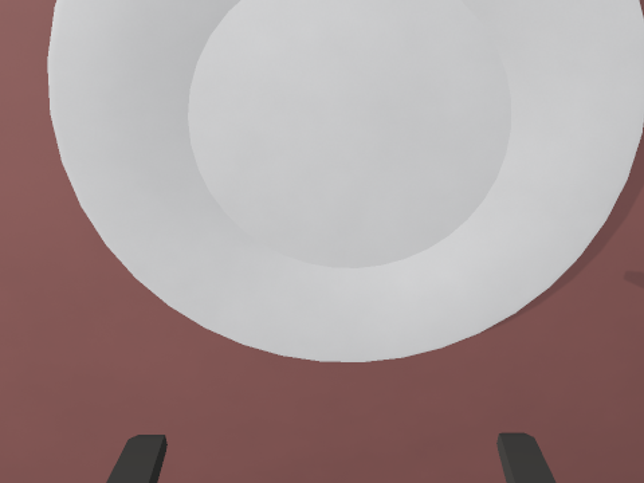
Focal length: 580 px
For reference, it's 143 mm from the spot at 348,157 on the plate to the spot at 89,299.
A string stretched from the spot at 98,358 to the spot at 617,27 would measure 274 mm.
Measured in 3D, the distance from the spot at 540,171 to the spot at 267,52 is 117 mm.
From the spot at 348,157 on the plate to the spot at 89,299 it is 143 mm.
